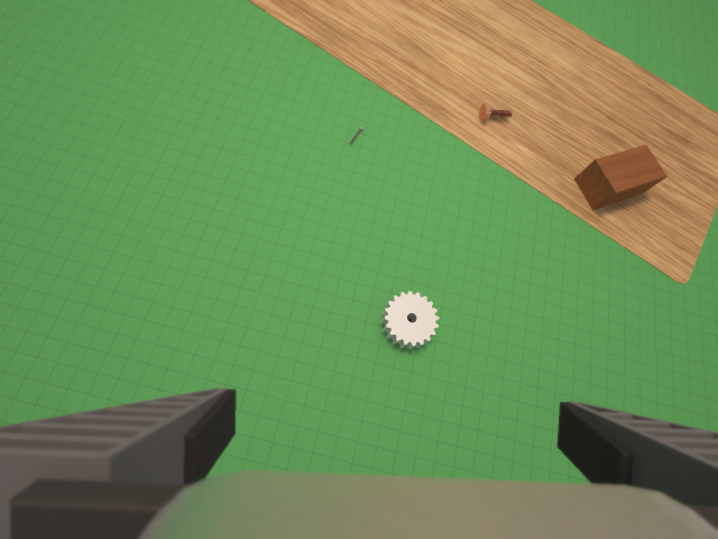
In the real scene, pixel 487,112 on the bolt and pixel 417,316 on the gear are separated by 260 millimetres, point to point.
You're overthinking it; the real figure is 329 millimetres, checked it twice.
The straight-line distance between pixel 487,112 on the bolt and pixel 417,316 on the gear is 329 millimetres.
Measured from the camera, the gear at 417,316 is 498 millimetres away.
